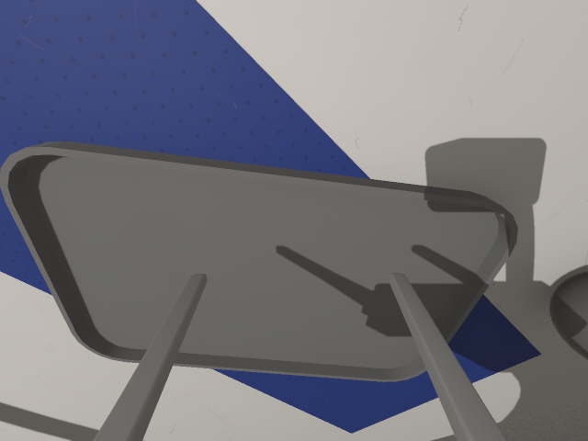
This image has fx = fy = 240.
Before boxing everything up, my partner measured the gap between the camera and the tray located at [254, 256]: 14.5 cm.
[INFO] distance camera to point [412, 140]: 11.5 cm.
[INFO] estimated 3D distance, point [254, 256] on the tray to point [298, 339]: 8.2 cm.
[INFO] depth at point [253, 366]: 19 cm.
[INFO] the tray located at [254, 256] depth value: 14.5 cm.
